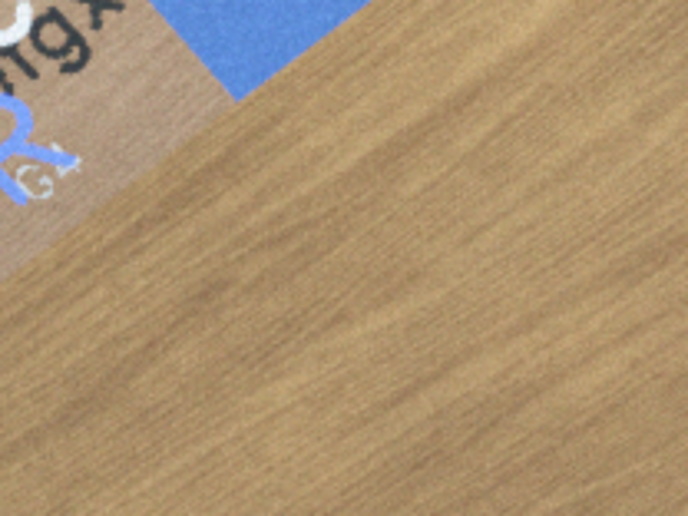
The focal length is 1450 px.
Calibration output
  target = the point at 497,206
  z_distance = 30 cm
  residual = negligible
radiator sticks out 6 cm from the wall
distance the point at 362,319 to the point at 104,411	6.1 cm.
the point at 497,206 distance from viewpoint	30 cm.
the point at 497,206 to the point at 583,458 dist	6.9 cm.
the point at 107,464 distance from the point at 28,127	8.3 cm.
